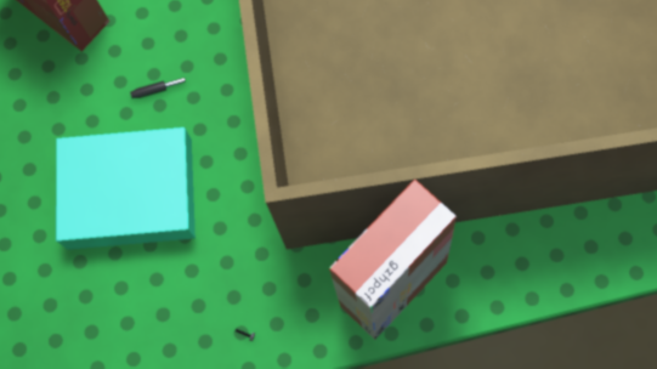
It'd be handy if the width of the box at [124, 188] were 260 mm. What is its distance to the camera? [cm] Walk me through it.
Actual span ≈ 11.2 cm
Edges: (56, 194), (192, 182)
Span in the image = √((192 − 56)² + (194 − 182)²) = 137 px
Focal length ≈ 1220 px
Distance from the camera = focal length × actual span / span in the image = 1220 × 11.2 / 137 = 99.7 cm
